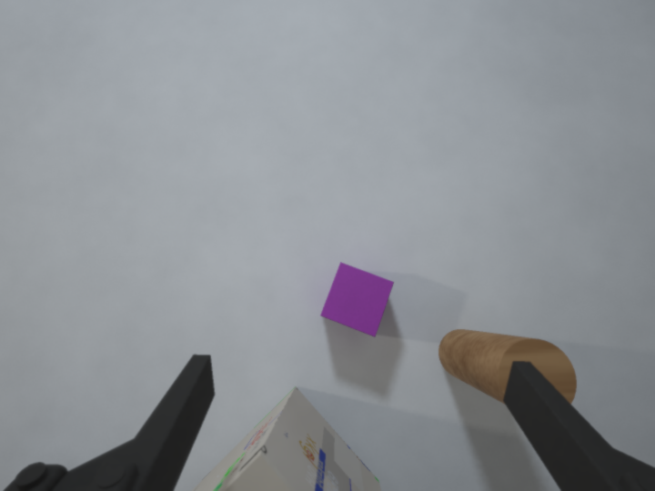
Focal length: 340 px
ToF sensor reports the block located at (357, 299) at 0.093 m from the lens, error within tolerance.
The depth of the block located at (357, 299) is 0.093 m.
